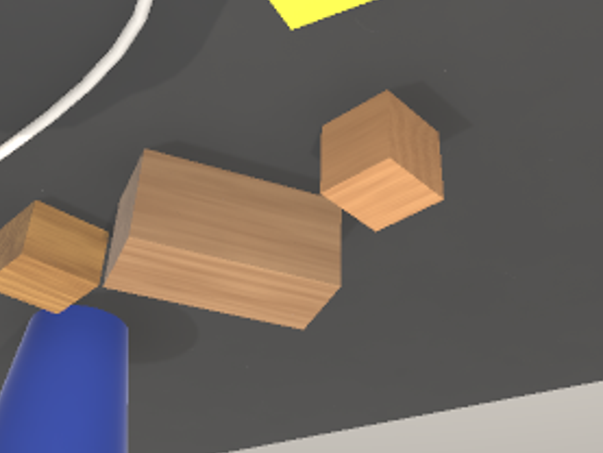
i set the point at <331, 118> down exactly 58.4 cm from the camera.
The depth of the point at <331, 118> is 58.4 cm.
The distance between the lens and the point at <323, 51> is 53.6 cm.
